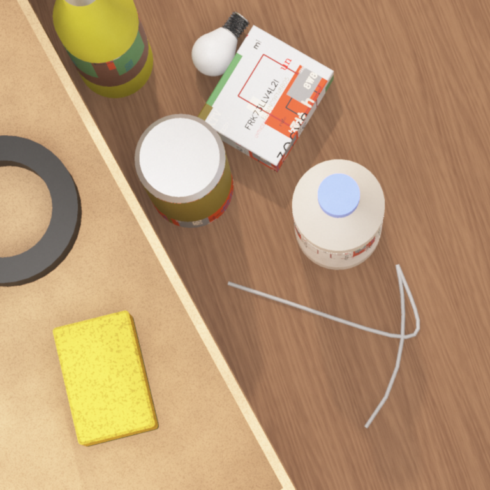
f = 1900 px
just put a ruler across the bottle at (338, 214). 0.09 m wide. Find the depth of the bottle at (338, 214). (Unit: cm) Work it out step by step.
Real size ~ 9.0 cm, as given
Endpoints: (293, 214), (383, 214)
Apparent size = 383 - 293 = 90 px
Distance = focal length * real size / apparent size = 1900 * 9.0 / 90 = 190.0 cm
